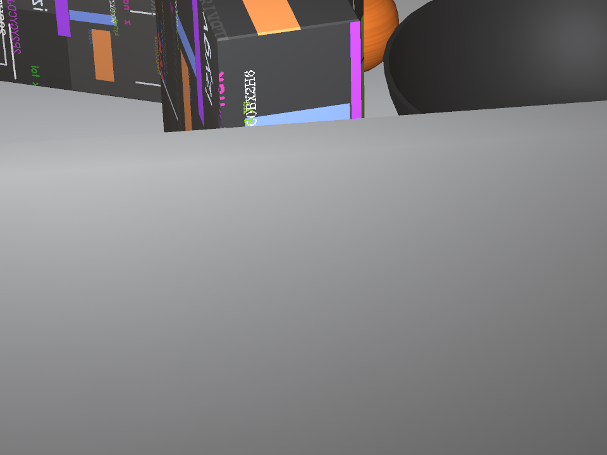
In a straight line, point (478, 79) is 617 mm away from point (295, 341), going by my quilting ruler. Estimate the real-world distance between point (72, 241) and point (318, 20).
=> 256 mm
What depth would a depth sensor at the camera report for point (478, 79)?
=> 1698 mm
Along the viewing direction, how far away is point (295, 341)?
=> 1121 mm
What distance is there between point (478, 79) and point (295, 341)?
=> 617 mm
